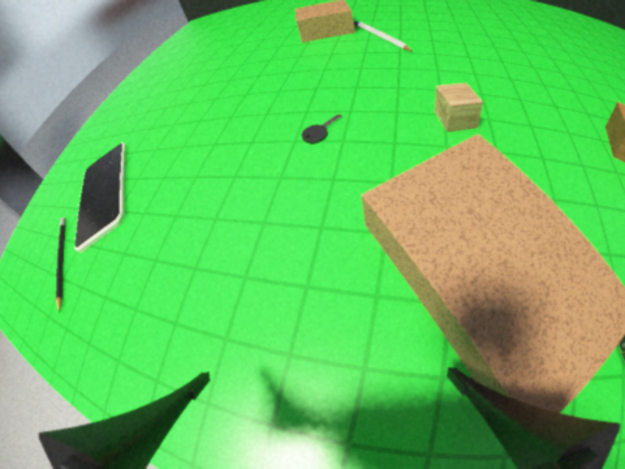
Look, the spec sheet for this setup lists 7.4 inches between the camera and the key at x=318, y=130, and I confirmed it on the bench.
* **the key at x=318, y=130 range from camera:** 7.4 inches.
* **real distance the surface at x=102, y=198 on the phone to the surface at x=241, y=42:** 10 inches.
